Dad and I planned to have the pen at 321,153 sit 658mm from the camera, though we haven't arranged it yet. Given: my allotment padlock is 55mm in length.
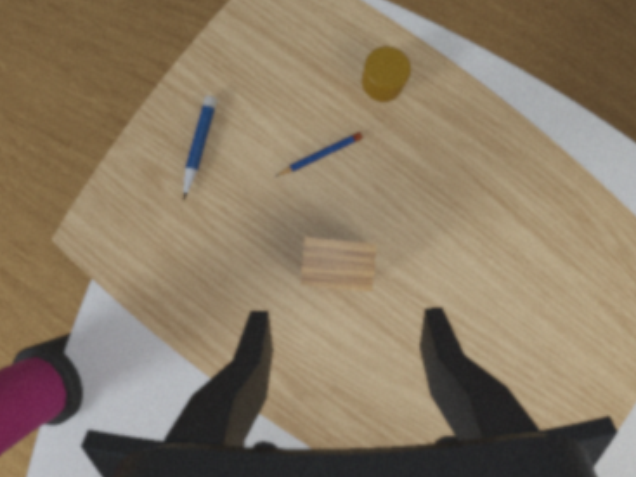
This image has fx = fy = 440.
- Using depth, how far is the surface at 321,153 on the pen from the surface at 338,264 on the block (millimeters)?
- About 111mm.
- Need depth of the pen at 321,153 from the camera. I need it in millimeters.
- About 404mm.
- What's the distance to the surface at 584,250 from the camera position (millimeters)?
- About 407mm.
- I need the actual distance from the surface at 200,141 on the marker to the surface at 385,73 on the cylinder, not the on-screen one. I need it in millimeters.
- About 182mm.
